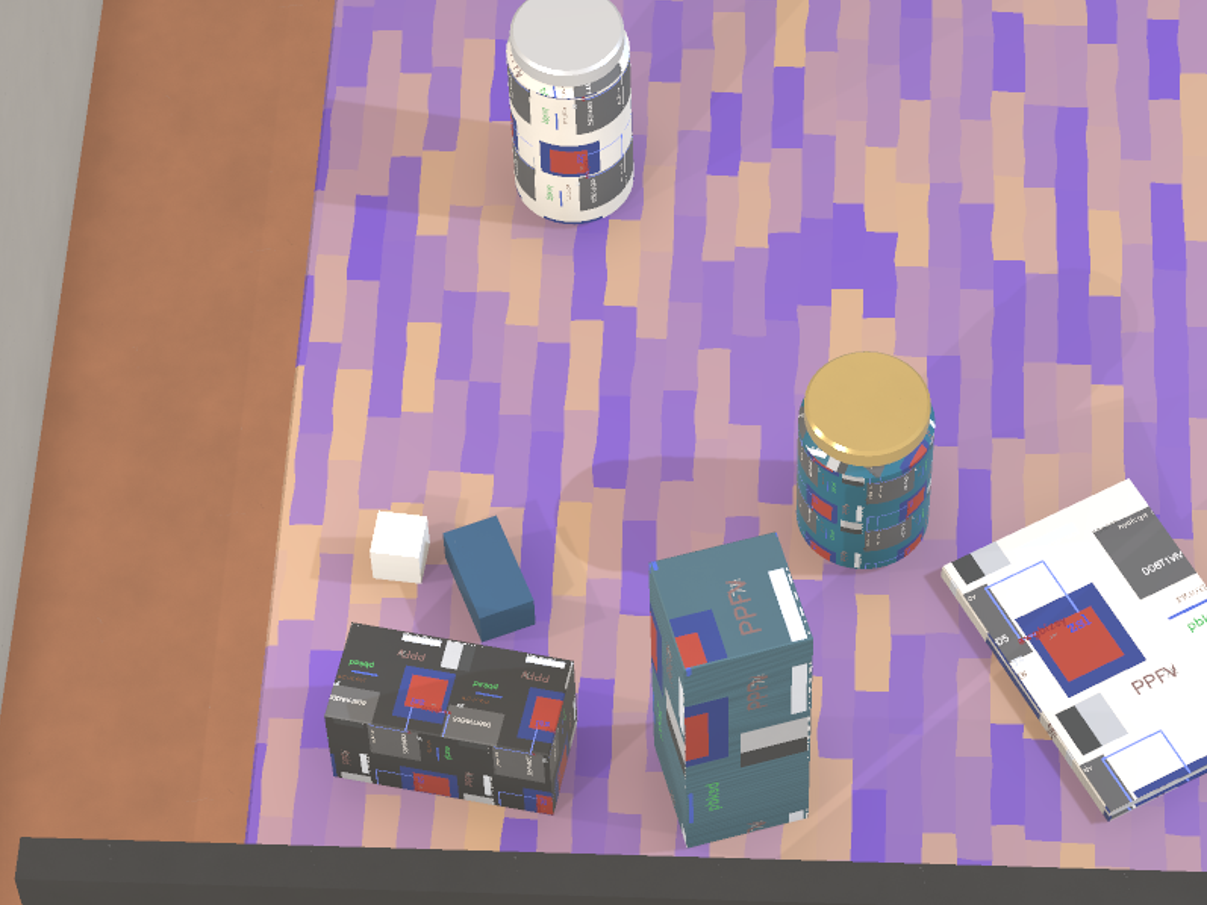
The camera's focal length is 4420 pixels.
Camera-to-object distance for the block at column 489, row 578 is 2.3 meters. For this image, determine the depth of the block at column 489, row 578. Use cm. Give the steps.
Distance from the camera: about 230.0 cm (given)
There's nothing to calculate: the depth is 230.0 cm.
